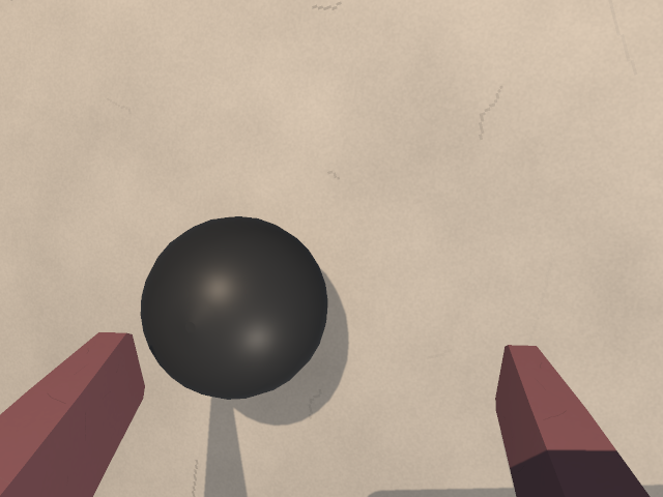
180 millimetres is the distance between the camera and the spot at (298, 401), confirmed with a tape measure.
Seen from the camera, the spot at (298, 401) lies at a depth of 180 millimetres.
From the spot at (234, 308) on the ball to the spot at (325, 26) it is 96 millimetres.
